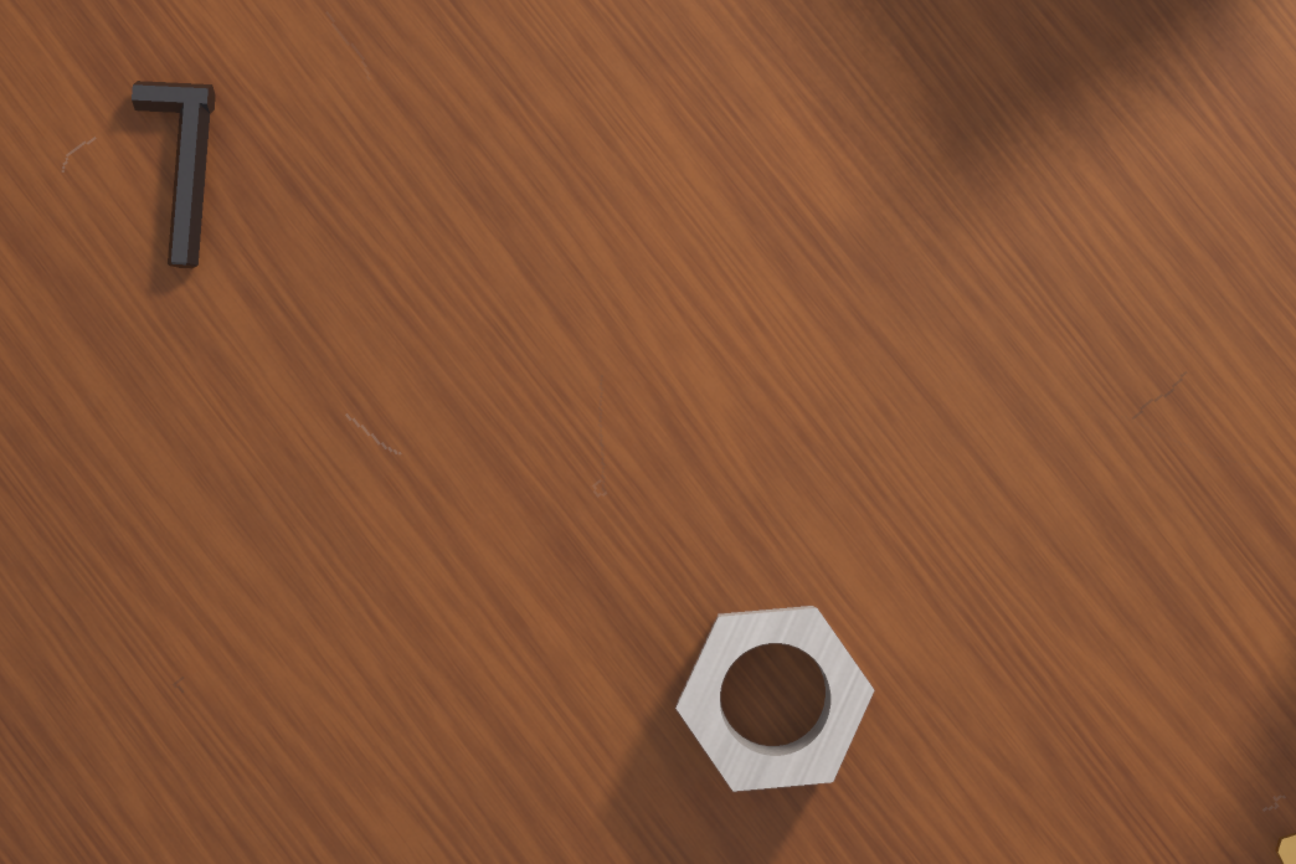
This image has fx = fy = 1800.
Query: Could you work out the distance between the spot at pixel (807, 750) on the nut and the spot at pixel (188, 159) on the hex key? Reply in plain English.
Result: Close to 6.5 inches.
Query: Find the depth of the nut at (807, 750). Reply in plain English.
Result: Estimated at 13.1 inches.
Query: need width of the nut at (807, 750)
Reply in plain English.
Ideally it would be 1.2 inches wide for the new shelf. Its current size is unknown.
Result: My estimate is 1.3 inches.
